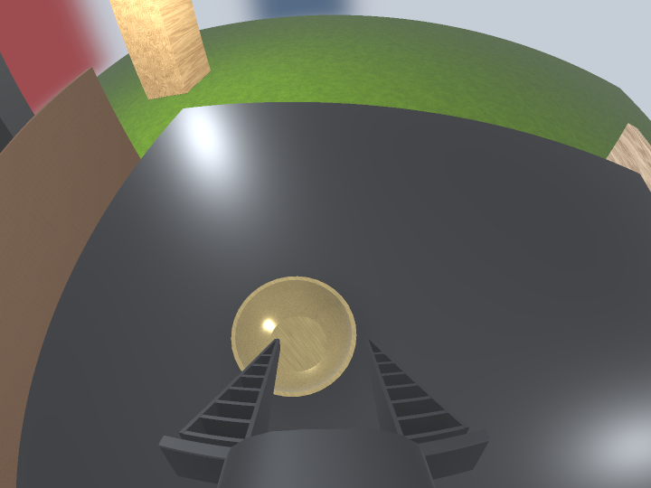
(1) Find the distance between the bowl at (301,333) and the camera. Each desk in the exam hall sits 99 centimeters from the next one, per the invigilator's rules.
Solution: Somewhere near 21.6 centimeters.
